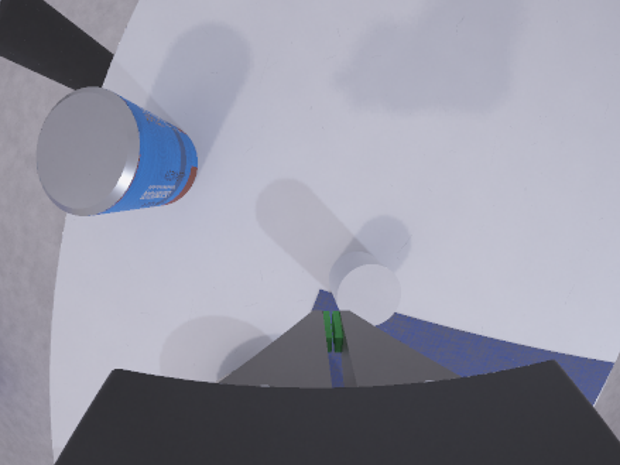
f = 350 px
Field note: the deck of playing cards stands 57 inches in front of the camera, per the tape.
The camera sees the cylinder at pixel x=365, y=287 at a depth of 9 inches.
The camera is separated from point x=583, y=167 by 11 inches.
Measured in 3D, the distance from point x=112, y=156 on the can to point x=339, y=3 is 9 inches.
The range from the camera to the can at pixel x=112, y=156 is 6 inches.
